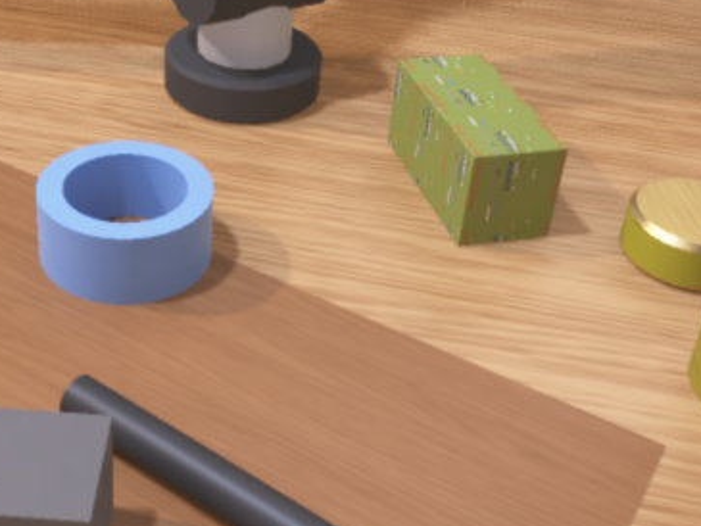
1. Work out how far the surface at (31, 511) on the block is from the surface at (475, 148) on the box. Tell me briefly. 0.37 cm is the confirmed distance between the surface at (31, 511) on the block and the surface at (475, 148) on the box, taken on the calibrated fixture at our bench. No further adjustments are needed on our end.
0.37 cm can't be right. It looks like about 36.9 cm.
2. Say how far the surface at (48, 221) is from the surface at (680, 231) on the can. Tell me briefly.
Looks like 38.5 cm.
